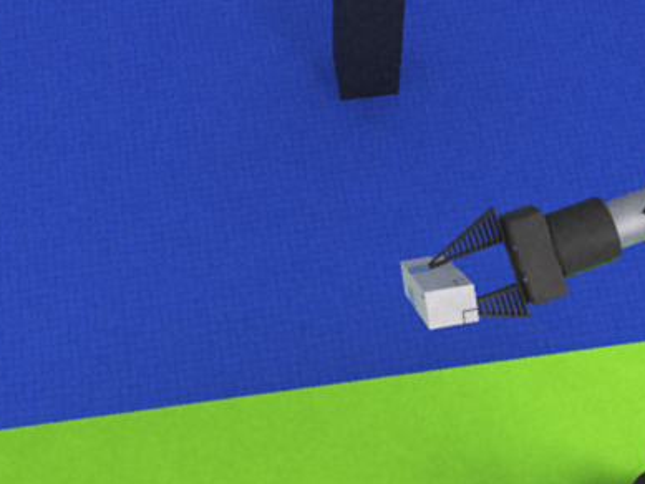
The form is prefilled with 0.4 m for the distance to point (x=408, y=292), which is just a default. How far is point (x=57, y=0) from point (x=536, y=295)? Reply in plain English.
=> It's about 1.7 m.
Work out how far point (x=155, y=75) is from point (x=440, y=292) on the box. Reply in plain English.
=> Approximately 1.6 m.
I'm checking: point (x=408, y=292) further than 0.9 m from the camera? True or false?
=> True.
